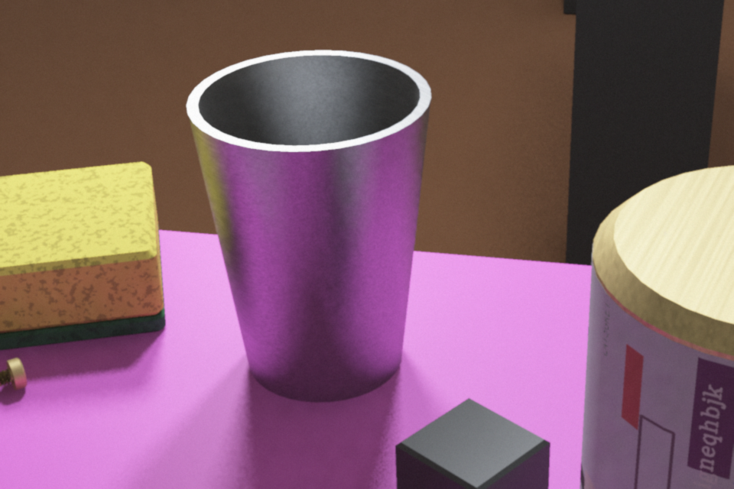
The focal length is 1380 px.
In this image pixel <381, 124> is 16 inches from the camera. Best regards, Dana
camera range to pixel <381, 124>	16 inches
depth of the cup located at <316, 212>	14.2 inches
